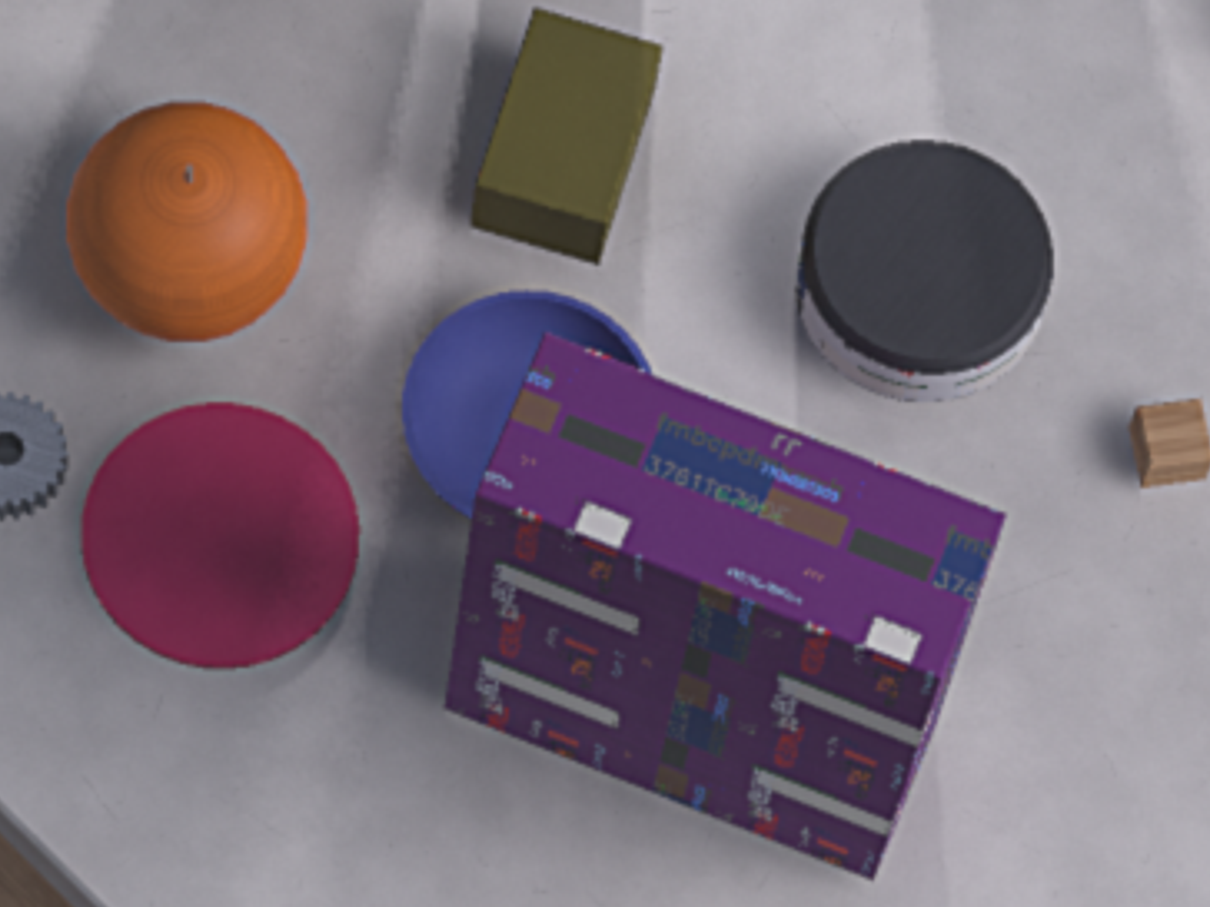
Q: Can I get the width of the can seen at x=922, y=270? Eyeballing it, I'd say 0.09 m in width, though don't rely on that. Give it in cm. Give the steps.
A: Depth ≈ 259.1 cm
Endpoints: (801, 240), (1046, 301)
Size in the image = √((1046 - 801)² + (301 - 240)²) = 252 px
Focal length ≈ 7720 px
Real size = depth · size in the image / focal length = 259.1 · 252 / 7720 = 8.5 cm
